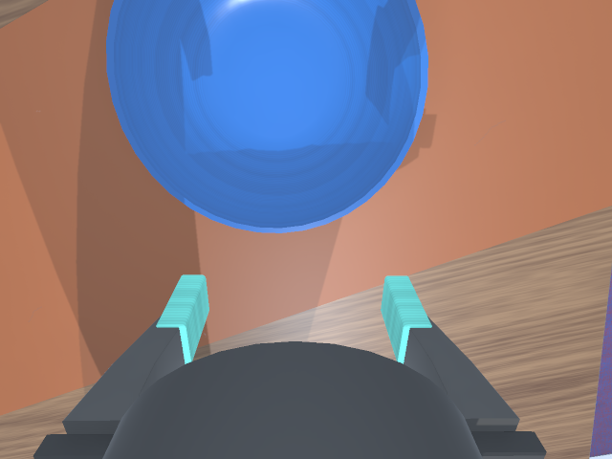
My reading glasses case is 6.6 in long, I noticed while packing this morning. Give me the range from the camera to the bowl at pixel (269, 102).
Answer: About 7.7 in
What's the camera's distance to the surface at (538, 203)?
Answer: About 8.9 in
